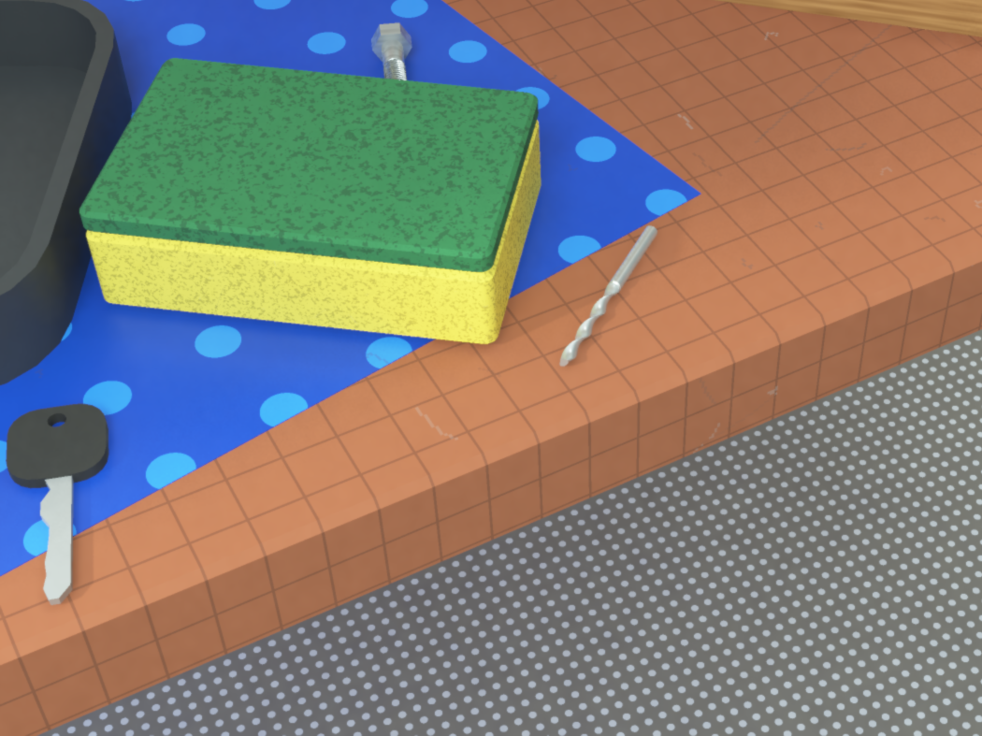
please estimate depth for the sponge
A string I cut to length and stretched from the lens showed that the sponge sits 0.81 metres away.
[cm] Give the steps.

Depth ~ 81.0 cm (as stated)
No estimate is needed, so the answer is 81.0 cm.
